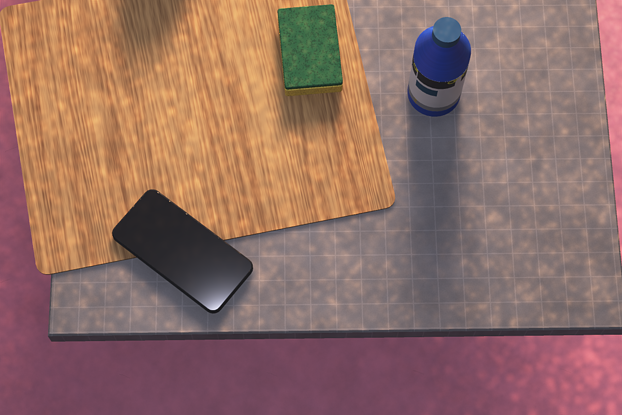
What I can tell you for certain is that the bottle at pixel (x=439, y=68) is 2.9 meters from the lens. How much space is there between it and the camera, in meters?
2.9 meters.
